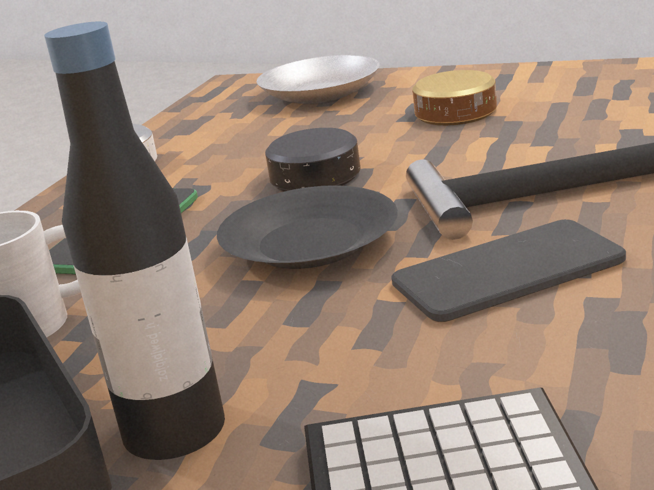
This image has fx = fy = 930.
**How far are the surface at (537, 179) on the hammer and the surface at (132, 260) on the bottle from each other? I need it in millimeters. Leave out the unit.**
396

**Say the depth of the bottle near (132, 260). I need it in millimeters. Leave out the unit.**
458

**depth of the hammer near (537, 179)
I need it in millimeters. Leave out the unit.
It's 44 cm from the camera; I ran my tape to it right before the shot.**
440

